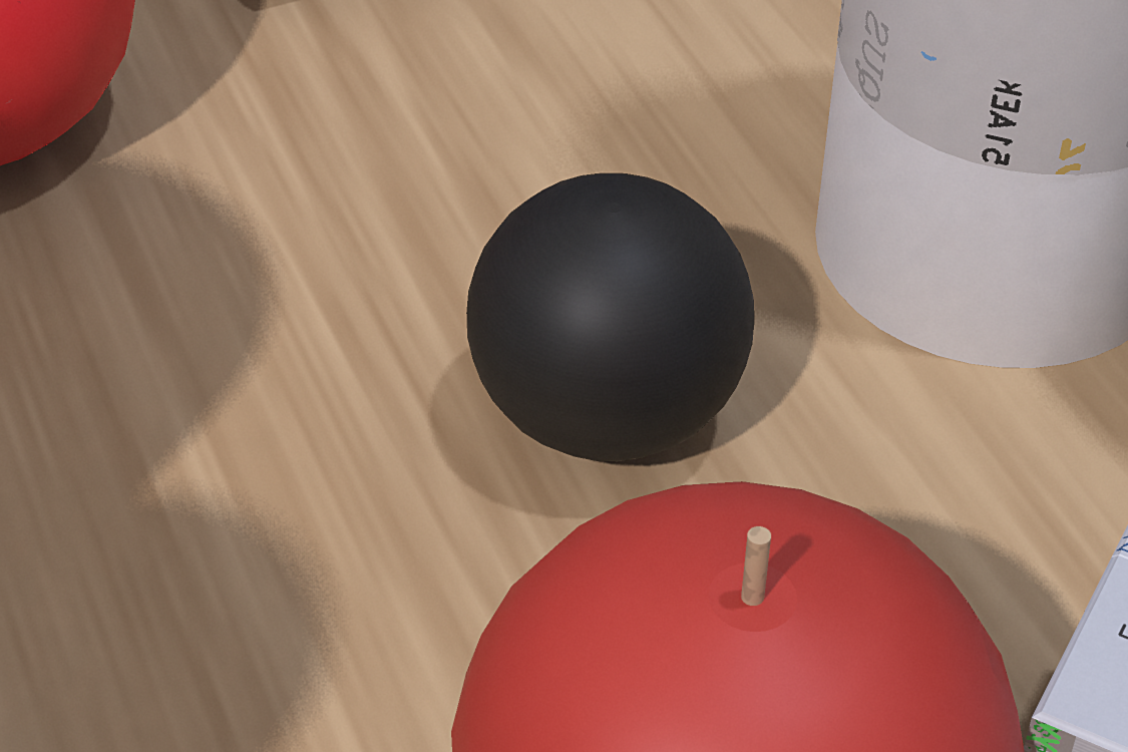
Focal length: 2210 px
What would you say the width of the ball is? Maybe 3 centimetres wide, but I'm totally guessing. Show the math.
Distance from the camera ≈ 32.1 cm
Edges: (508, 418), (712, 214)
Span in the image = sqrt((712 - 508)^2 + (418 - 214)^2) = 288 px
Physical span = distance from the camera * span in the image / focal length = 32.1 * 288 / 2210 = 4.2 cm
